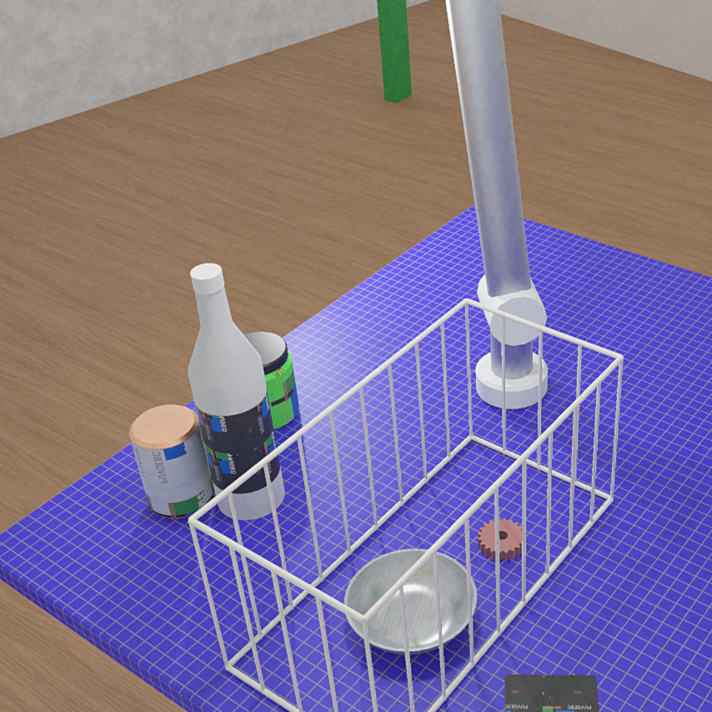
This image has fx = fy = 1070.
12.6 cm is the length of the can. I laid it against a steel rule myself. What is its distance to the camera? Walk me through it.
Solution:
True span = 12.6 cm (given)
Edges: (158, 406), (186, 516)
Span in the image = √((186 - 158)² + (516 - 406)²) = 114 px
Depth = focal length · true span / span in the image = 1070 · 12.6 / 114 = 118.3 cm
